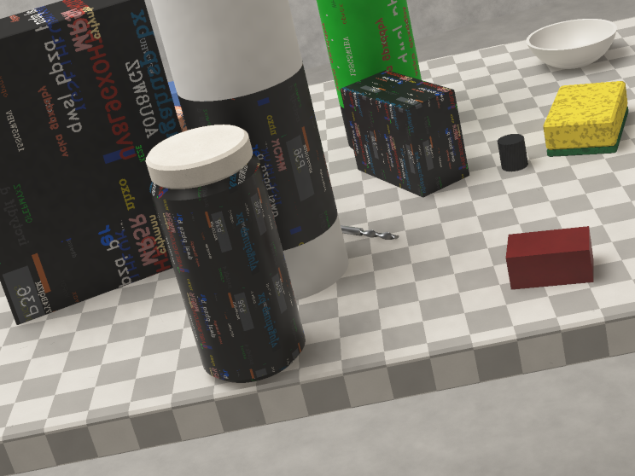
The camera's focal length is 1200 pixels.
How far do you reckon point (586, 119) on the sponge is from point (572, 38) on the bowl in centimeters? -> 25.5 centimetres
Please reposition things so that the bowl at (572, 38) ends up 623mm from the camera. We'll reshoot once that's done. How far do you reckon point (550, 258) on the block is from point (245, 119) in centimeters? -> 21.8 centimetres
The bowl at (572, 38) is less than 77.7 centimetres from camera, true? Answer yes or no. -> no
